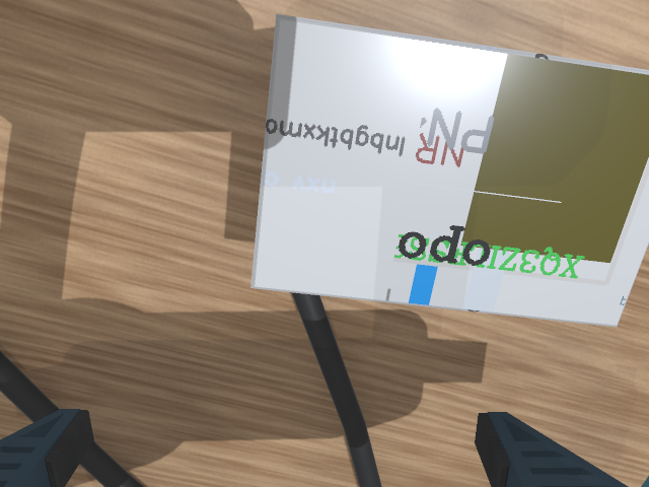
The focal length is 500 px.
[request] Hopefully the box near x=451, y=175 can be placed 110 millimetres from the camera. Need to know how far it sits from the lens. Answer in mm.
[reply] Approximately 90 millimetres.
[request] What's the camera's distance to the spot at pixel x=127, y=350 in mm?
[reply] Approximately 143 millimetres.
